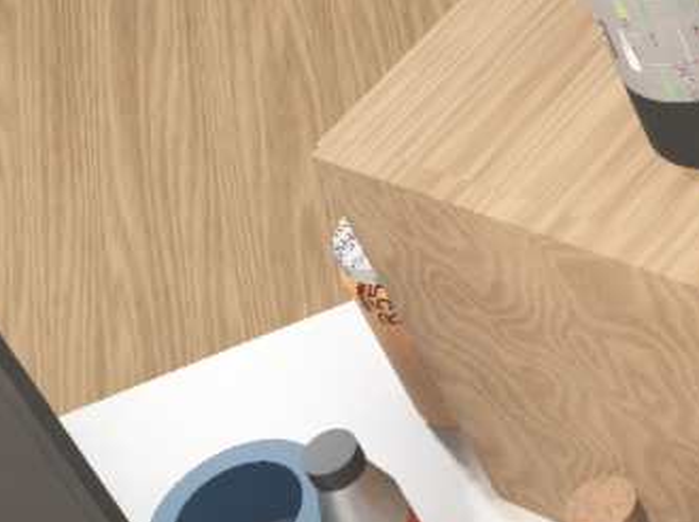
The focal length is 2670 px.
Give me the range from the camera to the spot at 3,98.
333.8 centimetres
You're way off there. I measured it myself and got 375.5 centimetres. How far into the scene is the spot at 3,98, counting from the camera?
375.5 centimetres
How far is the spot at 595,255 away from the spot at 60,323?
209.6 centimetres
